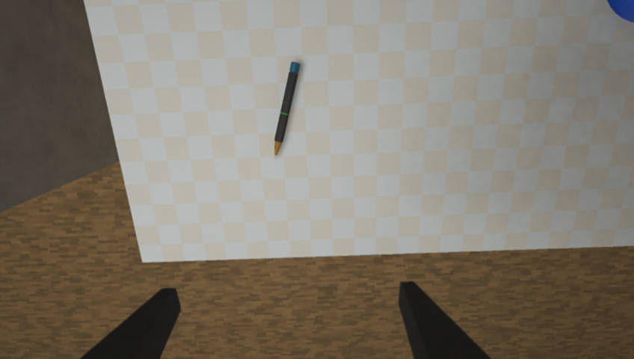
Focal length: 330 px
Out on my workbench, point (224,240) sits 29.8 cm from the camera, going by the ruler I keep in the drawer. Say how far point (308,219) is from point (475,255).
I get 95.1 cm.
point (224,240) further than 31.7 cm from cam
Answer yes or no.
No
